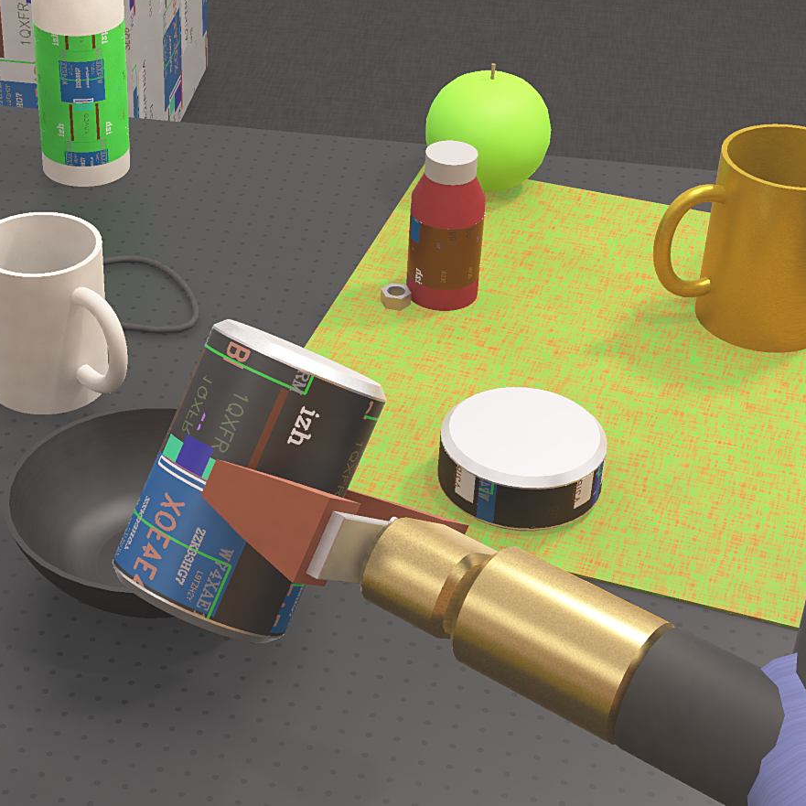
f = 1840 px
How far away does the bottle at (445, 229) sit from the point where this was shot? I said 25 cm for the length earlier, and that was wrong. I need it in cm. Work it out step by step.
True size ≈ 10.1 cm
Opposite edges: (439, 310), (452, 141)
Size in pixels = √((452 − 439)² + (310 − 141)²) = 169 px
Depth = focal length × true size ÷ size in pixels = 1840 × 10.1 ÷ 169 = 110.0 cm
